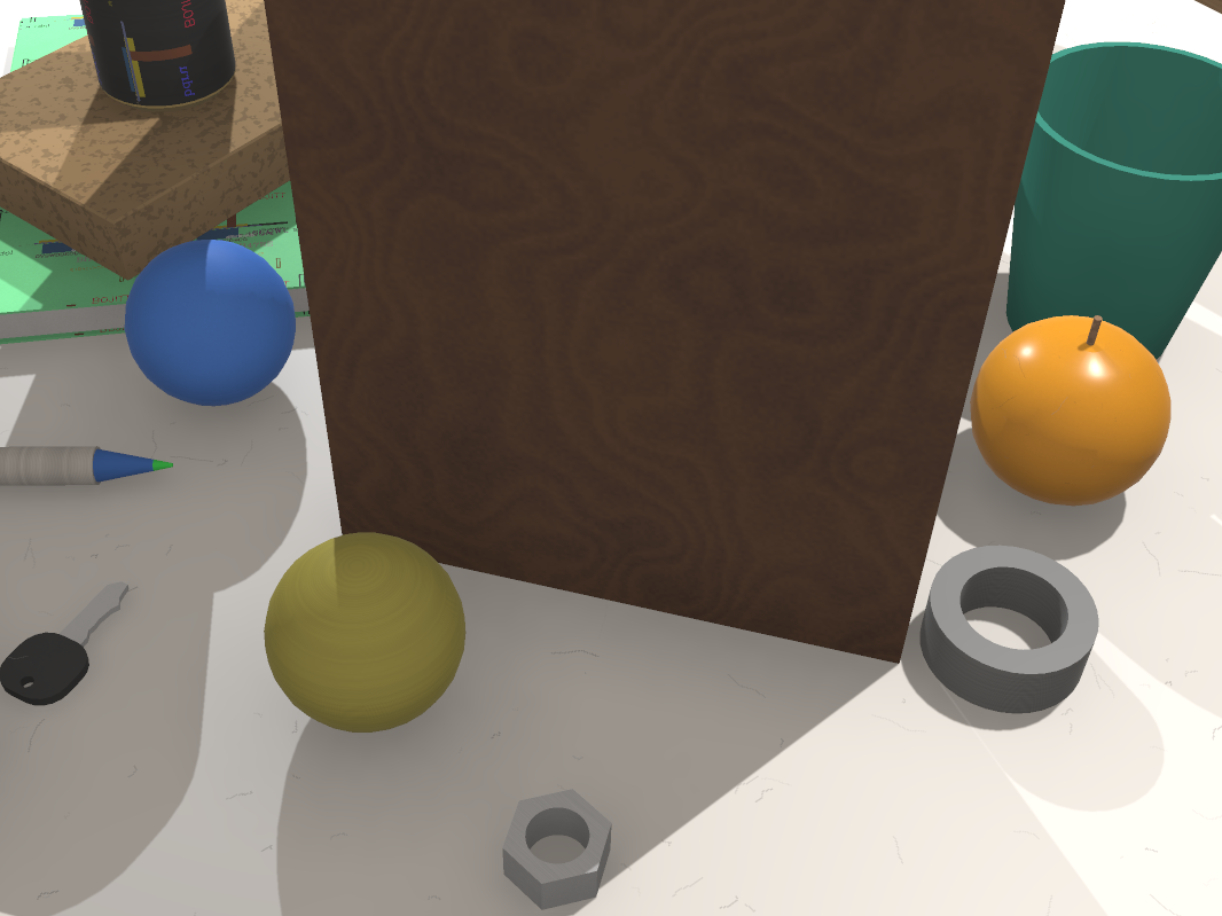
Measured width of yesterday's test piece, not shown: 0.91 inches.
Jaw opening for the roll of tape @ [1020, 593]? Roughly 1.9 inches
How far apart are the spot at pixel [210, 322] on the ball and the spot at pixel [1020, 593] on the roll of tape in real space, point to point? Roughly 10.7 inches
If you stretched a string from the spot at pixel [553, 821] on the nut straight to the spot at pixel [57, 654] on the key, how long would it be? Roughly 6.3 inches
